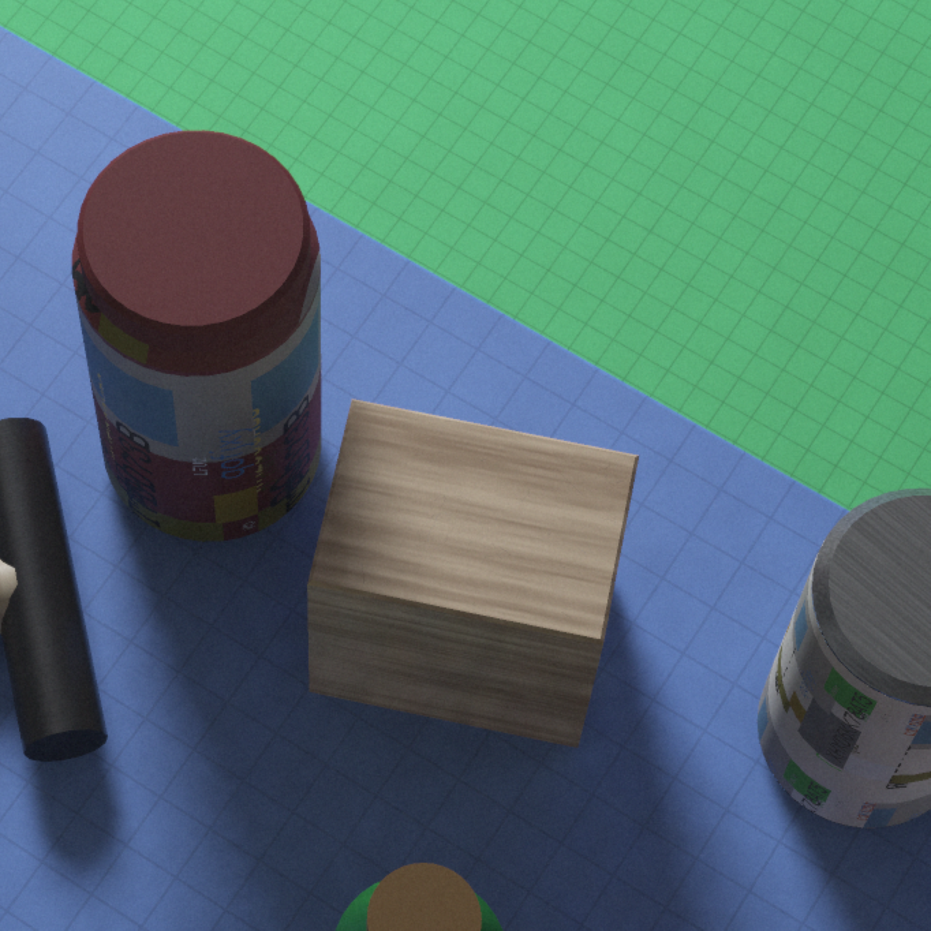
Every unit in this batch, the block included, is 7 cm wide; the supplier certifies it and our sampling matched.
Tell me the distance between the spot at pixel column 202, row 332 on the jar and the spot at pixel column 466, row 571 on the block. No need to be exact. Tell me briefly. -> 9 cm
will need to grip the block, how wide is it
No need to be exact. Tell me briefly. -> Based on your figure, 7 cm.
